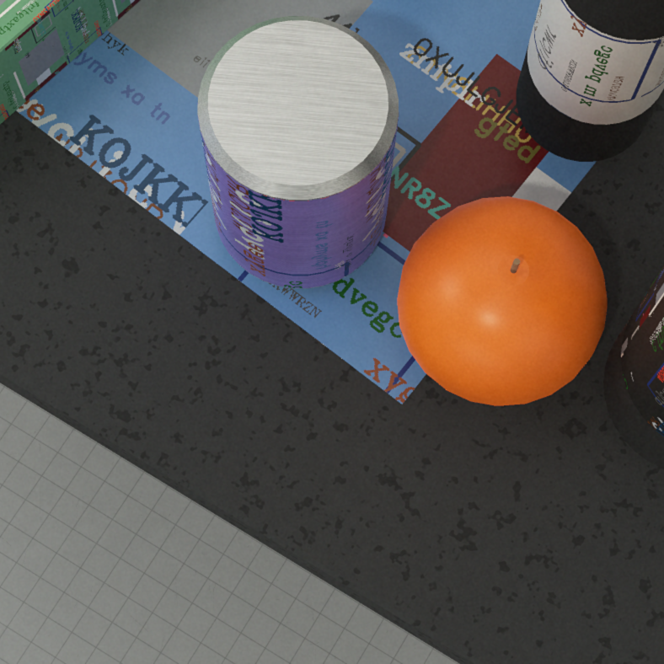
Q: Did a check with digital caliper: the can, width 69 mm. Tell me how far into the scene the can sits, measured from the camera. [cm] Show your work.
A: Real size ≈ 6.9 cm (given)
Opposite edges: (204, 152), (393, 152)
Size in the image = 393 - 204 = 189 px
Focal length ≈ 1580 px
Depth = focal length · real size / size in the image = 1580 · 6.9 / 189 = 57.7 cm
